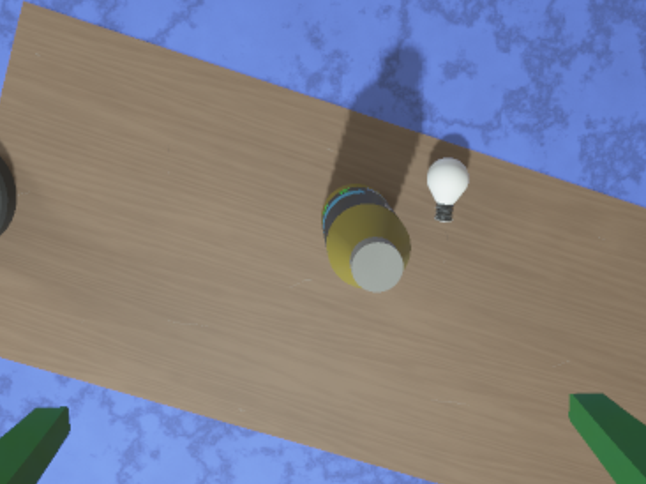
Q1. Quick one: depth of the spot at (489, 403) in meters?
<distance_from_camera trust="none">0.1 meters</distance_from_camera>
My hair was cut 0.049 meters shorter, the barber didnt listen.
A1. 0.56

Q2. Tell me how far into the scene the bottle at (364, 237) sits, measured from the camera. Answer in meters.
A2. 0.397

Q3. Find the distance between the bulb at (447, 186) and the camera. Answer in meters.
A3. 0.482

